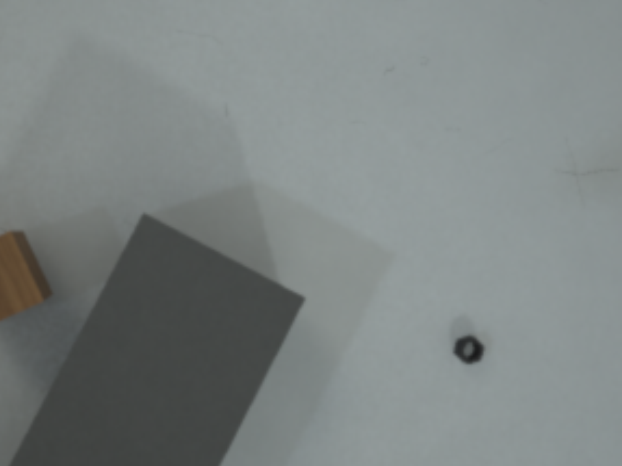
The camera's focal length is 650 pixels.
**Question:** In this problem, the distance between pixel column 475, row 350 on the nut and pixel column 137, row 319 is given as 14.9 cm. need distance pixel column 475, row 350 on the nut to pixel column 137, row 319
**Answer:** It's 14.9 cm, as stated.

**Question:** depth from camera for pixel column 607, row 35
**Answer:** It's 30.5 cm away.

